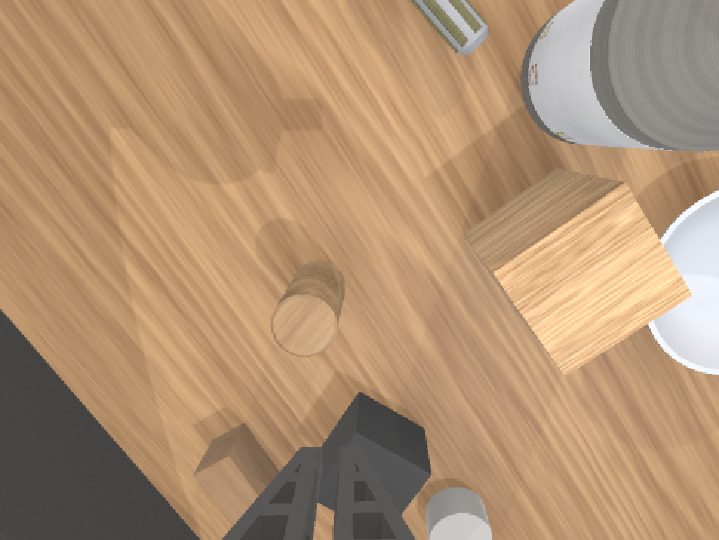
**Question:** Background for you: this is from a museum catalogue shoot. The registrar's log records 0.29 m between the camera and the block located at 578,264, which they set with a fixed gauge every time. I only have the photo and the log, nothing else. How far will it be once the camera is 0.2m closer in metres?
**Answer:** 0.09

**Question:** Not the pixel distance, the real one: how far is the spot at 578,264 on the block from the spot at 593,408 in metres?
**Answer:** 0.198

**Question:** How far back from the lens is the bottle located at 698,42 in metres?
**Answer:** 0.201

